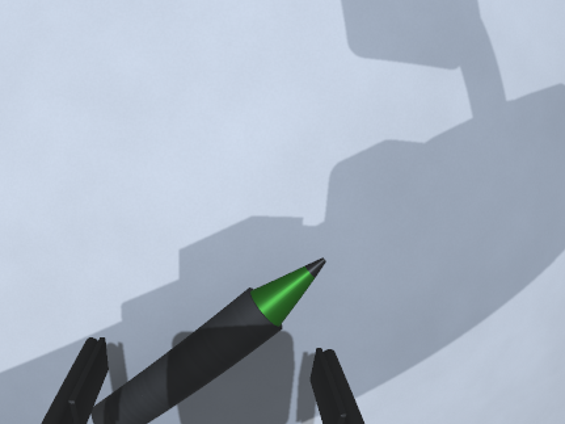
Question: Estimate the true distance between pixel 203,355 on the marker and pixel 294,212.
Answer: As the crow flies, pixel 203,355 on the marker to pixel 294,212 is 0.053 m.

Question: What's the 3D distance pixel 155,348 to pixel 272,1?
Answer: The Euclidean distance from pixel 155,348 to pixel 272,1 measures 0.122 m.

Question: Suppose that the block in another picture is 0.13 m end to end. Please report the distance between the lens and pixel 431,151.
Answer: The range from the camera to pixel 431,151 is 0.128 m.

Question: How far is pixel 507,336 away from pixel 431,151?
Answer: Between pixel 507,336 and pixel 431,151, the distance is 0.103 m.

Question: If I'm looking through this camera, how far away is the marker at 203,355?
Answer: The marker at 203,355 sits 0.114 m from the camera.

